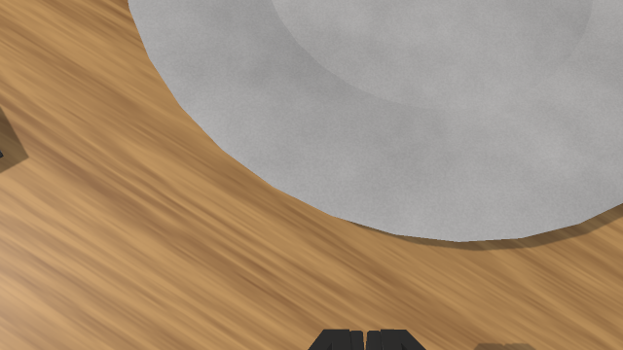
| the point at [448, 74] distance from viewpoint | 19.9 centimetres. |
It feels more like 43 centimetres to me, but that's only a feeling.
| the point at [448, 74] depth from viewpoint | 19.9 centimetres. |
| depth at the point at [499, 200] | 17.5 centimetres. |
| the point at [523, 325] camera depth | 17.8 centimetres. |
